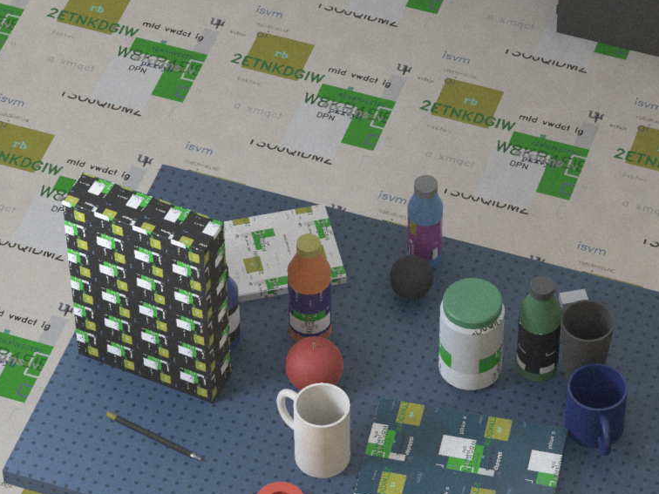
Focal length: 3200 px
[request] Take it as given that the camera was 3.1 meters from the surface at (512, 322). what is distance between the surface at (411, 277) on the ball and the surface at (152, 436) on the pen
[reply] about 0.3 meters
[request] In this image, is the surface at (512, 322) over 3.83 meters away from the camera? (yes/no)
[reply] no
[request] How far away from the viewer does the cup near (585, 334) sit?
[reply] about 3.04 meters
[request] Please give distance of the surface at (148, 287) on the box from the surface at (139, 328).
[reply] about 0.07 meters
